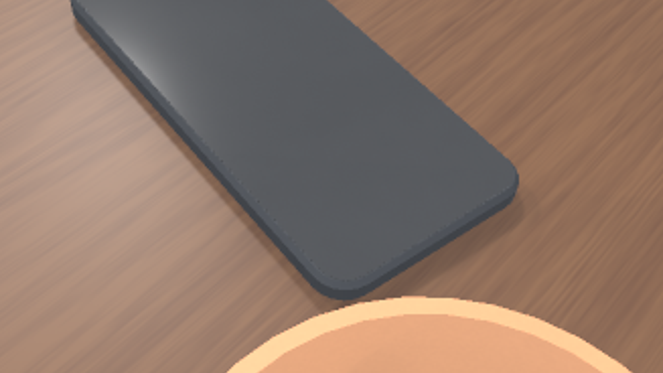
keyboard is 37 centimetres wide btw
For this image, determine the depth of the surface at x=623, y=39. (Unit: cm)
32 cm or so.
